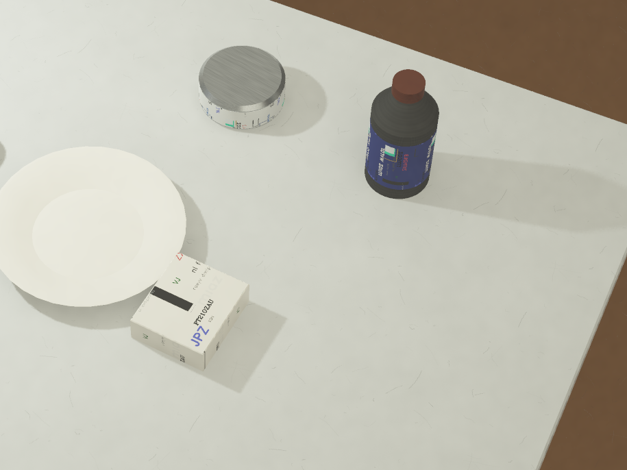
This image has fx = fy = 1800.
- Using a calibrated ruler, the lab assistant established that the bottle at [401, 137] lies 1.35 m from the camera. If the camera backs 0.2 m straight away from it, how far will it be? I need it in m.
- 1.55 m
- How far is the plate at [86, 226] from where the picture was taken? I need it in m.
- 1.38 m
